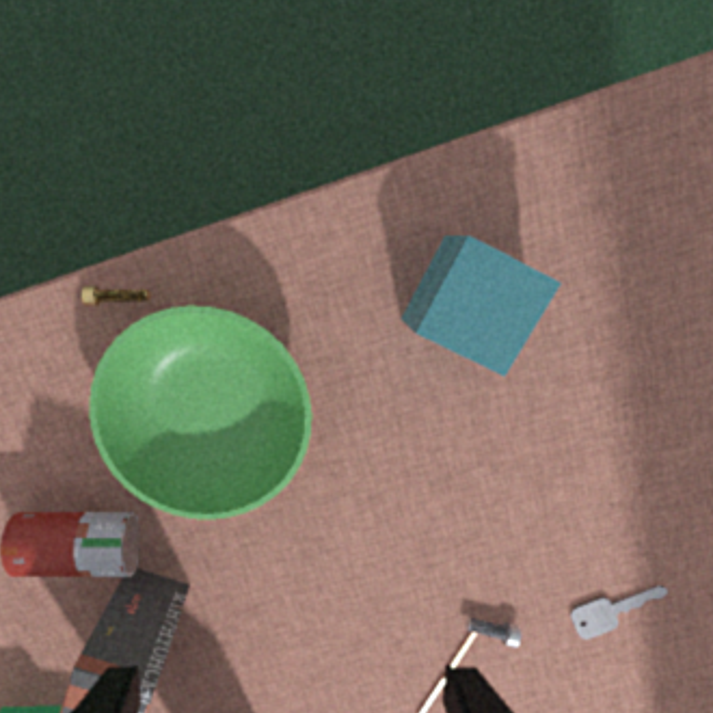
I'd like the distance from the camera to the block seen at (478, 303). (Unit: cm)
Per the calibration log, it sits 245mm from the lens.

24.5 cm

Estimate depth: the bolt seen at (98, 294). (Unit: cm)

26.5 cm

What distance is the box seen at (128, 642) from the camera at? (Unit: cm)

24.6 cm

